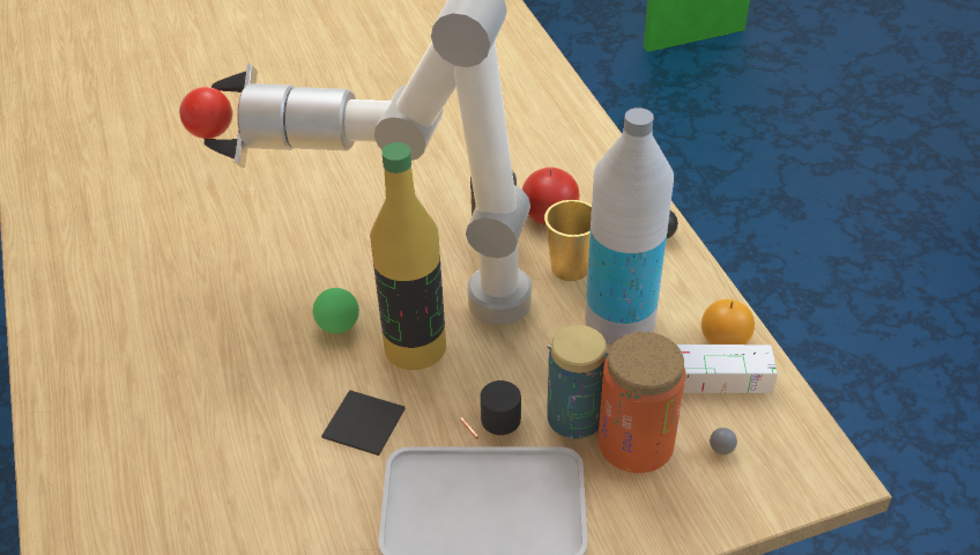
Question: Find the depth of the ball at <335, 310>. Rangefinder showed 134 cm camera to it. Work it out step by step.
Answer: Depth = 134.0 cm, as given
Answer: 134.0 cm
